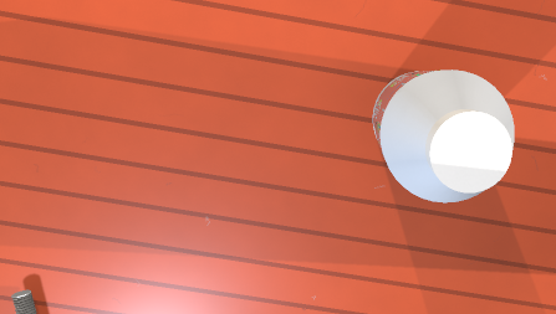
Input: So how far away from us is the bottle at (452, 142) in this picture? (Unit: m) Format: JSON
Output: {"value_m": 0.195}
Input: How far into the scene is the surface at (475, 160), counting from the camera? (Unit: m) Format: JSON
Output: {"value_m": 0.195}
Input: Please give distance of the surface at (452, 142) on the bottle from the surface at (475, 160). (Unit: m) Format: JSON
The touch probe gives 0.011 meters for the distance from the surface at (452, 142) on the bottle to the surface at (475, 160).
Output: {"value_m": 0.011}
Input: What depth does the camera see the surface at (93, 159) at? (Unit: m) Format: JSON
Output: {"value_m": 0.377}
